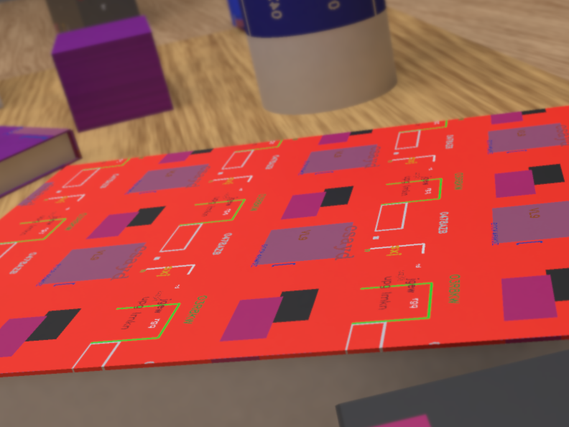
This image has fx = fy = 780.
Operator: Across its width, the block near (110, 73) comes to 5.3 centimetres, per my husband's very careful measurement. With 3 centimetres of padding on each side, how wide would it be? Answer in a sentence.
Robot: It works out to 11.3 centimetres.
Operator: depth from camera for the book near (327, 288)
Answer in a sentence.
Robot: The depth is 16.7 centimetres.
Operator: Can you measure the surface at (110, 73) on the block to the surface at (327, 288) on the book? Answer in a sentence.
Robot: It comes to 30.1 centimetres.
